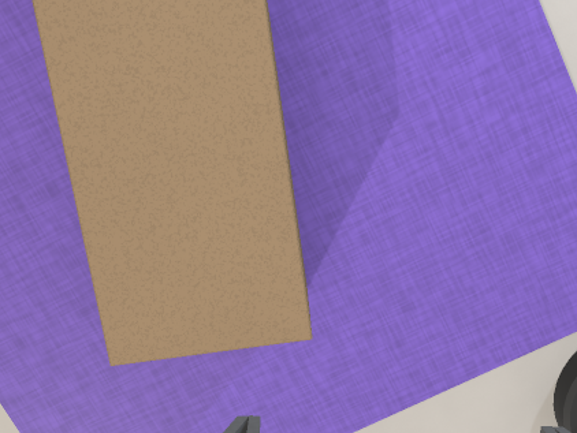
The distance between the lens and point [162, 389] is 50 cm.
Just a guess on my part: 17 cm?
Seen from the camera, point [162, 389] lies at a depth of 50 cm.
